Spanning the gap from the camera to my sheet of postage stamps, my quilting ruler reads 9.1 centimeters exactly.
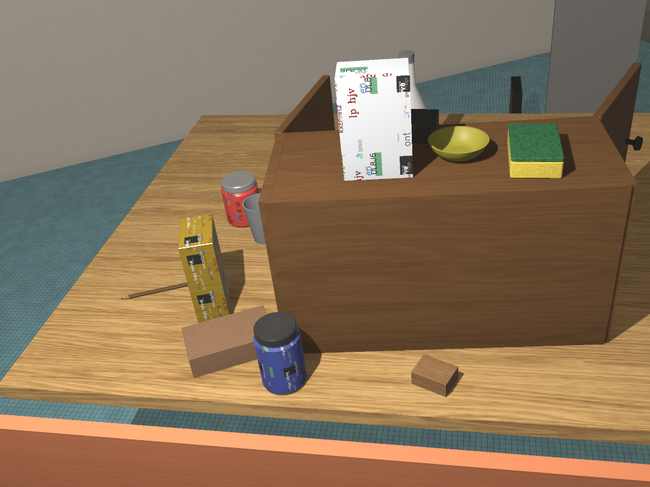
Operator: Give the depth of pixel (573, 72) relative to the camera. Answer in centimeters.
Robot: about 283.3 centimeters
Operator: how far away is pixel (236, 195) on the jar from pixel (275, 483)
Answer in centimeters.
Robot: about 73.1 centimeters
